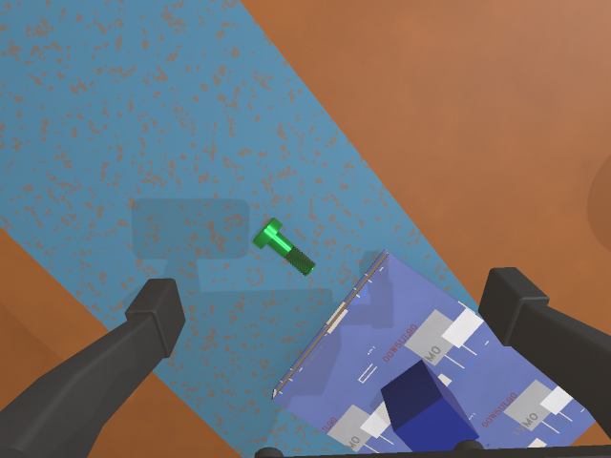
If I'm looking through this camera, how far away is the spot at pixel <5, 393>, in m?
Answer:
0.25
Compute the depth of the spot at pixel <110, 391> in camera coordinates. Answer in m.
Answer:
0.08
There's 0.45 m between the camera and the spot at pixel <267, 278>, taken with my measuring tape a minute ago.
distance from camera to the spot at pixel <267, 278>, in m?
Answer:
0.45
